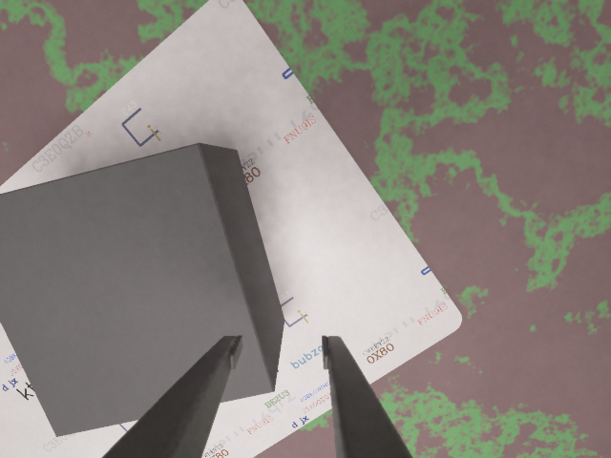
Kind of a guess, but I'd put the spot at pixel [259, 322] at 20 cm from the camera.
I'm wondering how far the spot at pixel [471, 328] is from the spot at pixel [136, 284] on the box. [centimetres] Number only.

23.1

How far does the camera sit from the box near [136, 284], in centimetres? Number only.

14.8

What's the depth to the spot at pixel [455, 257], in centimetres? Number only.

22.5

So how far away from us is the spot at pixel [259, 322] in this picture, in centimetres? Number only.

16.2

